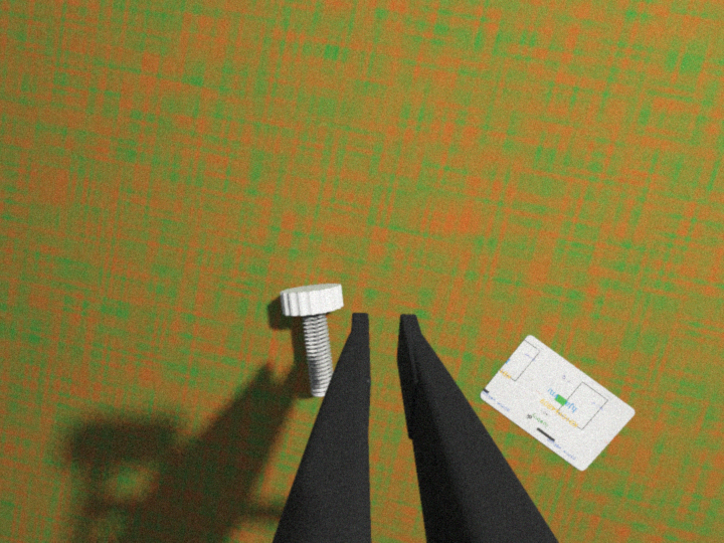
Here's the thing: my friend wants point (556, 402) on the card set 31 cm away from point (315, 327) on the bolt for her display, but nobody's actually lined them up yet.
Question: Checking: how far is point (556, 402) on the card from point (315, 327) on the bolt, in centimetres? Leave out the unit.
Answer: 17

